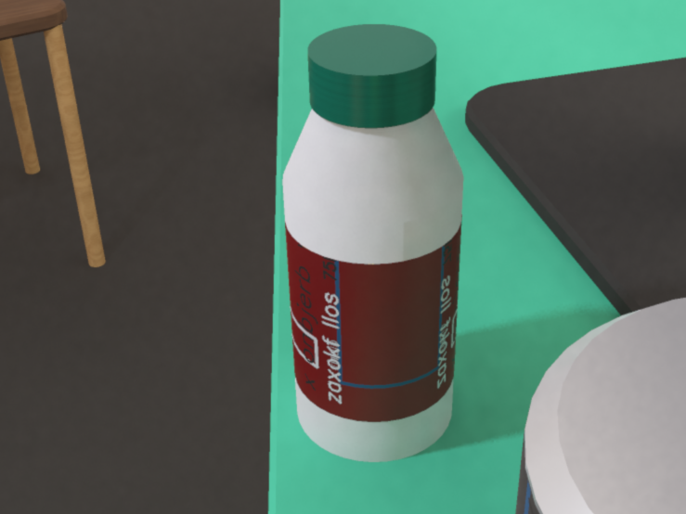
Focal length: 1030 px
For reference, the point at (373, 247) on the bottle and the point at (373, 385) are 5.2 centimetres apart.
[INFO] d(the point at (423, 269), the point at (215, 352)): 162.2 centimetres
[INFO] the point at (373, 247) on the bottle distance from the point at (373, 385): 5.2 centimetres
